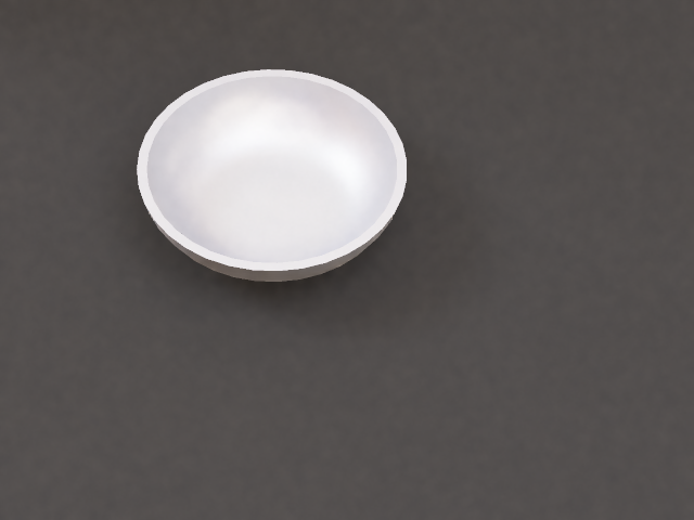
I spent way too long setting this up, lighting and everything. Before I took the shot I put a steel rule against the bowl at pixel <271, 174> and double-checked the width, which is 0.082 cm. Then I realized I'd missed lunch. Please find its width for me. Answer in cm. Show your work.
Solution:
0.082 cm can't be right, so I'll go by the picture.
Distance ≈ 51.6 cm
Opposite edges: (138, 175), (406, 175)
Size in pixels = 406 - 138 = 268 px
Focal length ≈ 1690 px
Physical size = distance * size in pixels / focal length = 51.6 * 268 / 1690 = 8.2 cm
